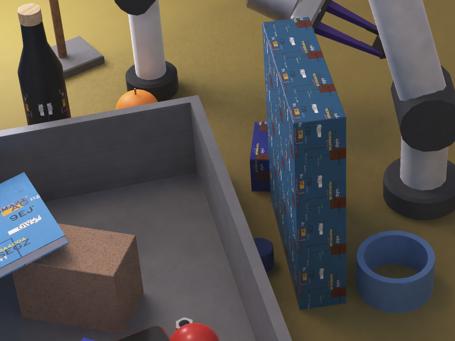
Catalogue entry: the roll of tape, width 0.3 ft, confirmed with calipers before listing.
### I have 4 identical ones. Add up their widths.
1.2 ft

